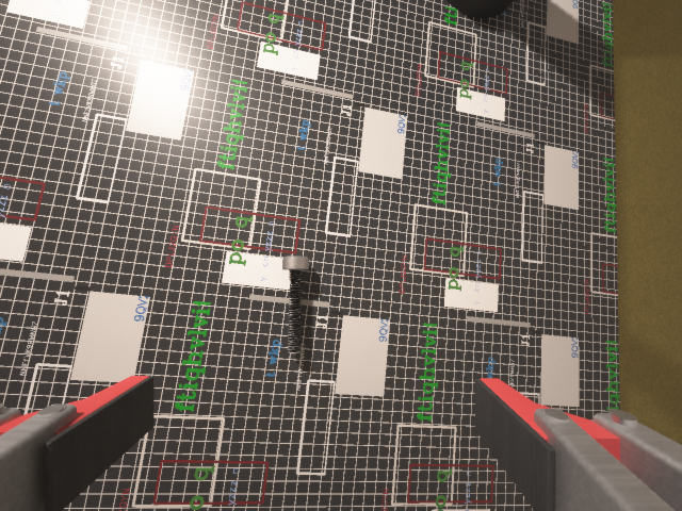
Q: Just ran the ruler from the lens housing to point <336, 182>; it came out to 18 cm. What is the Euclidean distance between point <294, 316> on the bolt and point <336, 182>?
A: 9 cm
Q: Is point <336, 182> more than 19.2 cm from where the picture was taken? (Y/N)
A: N
